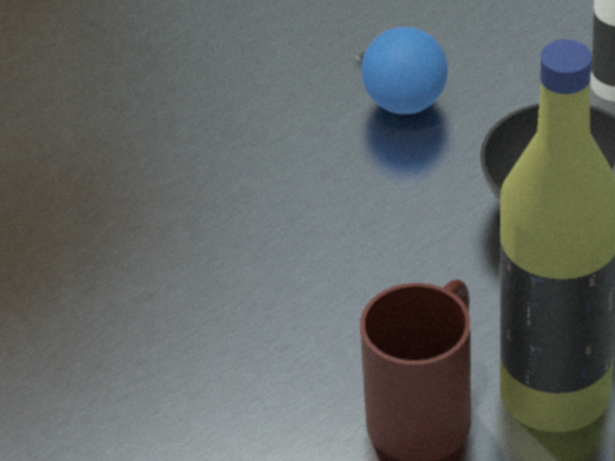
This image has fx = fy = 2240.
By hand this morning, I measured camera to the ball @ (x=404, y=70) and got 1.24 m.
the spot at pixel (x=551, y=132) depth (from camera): 0.99 m.
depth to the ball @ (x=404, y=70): 1.24 m.
